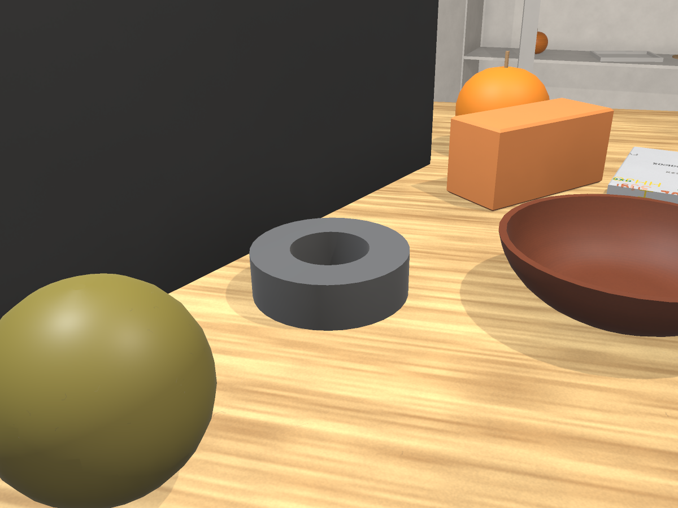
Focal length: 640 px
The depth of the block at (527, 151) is 335 millimeters.
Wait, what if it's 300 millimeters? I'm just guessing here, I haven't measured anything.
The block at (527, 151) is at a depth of 335 millimeters.
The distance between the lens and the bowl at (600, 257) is 273 millimeters.
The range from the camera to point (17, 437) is 131 millimeters.
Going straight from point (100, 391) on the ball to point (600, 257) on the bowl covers 216 millimeters.
